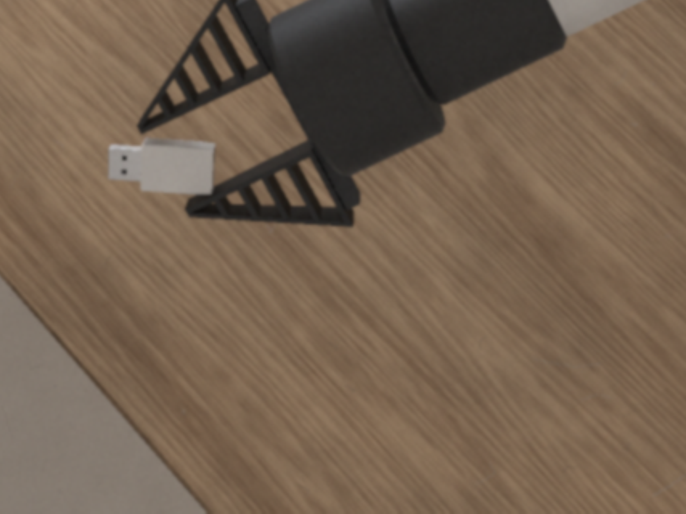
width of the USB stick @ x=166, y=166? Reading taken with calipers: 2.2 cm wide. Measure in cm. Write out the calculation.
Actual size ~ 2.2 cm, as given
There's nothing to calculate: the width is 2.2 cm.
